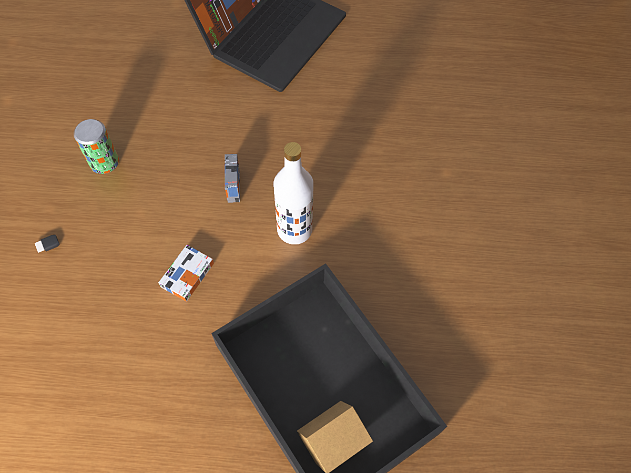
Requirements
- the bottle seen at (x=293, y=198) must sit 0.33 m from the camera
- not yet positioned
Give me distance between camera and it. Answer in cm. 122.9 cm
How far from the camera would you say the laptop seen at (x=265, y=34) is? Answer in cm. 164.8 cm
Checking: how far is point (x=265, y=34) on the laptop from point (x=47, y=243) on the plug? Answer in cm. 73.4 cm
